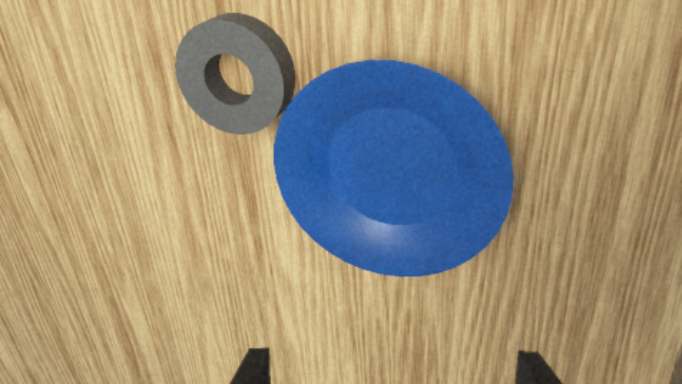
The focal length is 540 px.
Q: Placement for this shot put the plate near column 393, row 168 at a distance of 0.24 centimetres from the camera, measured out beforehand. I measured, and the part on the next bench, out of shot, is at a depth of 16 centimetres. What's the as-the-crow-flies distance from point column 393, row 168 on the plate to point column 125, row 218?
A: 23 centimetres
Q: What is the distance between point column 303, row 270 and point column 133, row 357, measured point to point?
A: 23.1 centimetres
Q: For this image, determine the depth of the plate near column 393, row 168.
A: Roughly 33.9 centimetres. The 0.24 centimetres figure must have the wrong number or unit.
